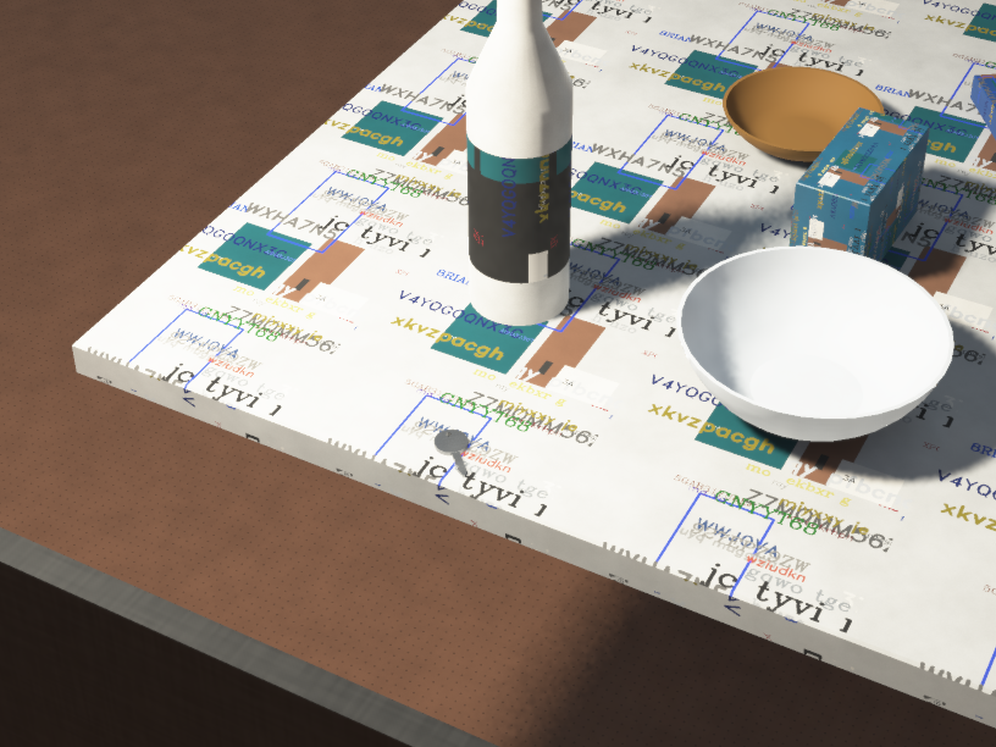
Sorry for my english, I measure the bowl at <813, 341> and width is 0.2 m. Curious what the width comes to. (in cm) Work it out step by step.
Actual size ~ 20.0 cm, as given
No estimate is needed, so the answer is 20.0 cm.
